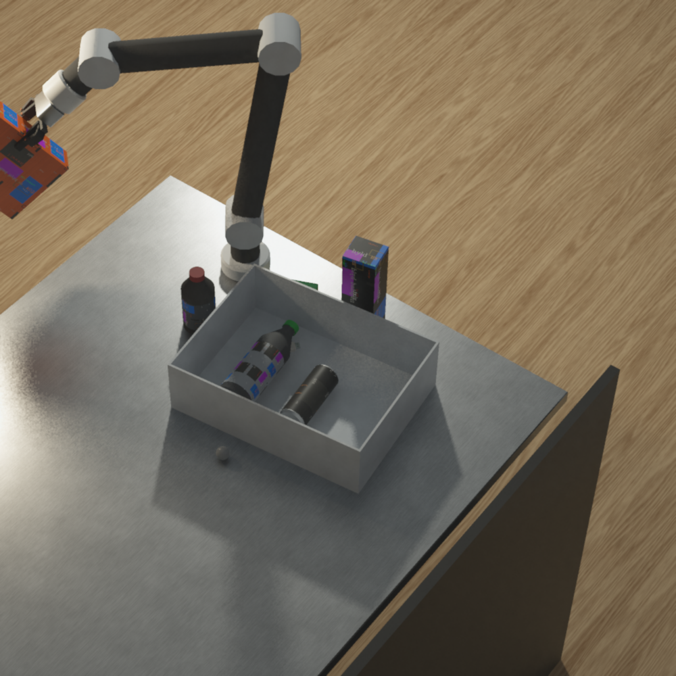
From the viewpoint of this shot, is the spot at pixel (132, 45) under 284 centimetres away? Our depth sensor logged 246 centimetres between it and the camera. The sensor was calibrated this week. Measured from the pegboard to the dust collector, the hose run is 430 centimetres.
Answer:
yep
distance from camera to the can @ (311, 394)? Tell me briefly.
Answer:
Depth: 252 centimetres.
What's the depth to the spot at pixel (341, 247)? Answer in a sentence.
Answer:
That's 375 centimetres.
